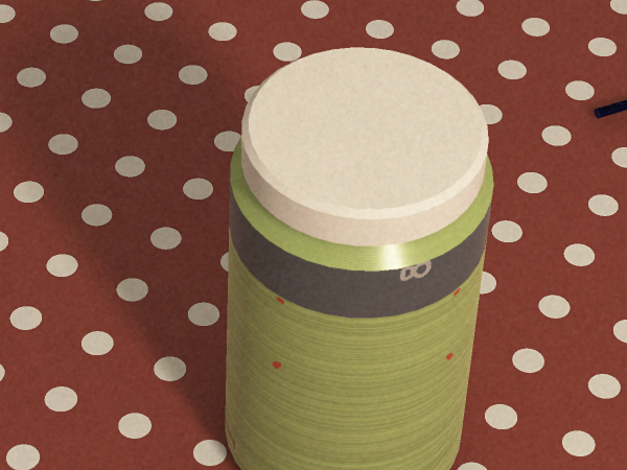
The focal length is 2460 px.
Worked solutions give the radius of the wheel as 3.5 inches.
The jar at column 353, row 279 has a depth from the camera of 27.8 inches.
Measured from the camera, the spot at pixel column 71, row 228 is 34.7 inches away.
